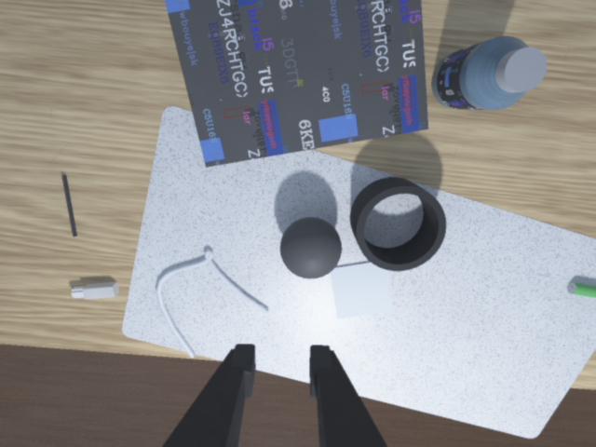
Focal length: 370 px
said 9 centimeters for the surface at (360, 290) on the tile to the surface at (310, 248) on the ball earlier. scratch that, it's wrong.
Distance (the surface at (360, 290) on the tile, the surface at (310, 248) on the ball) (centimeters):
12
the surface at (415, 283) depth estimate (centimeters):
44
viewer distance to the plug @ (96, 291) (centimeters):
43
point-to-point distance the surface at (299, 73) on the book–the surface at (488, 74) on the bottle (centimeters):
17
